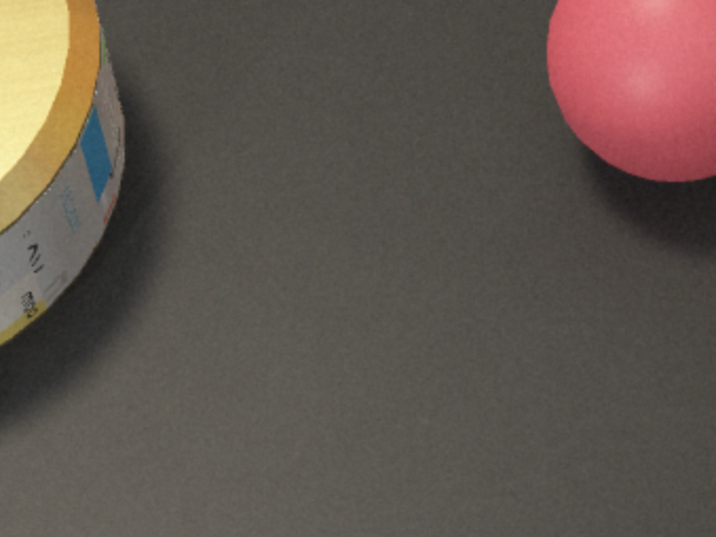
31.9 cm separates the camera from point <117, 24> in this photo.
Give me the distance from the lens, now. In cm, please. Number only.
31.9

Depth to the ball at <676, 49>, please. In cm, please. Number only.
27.6

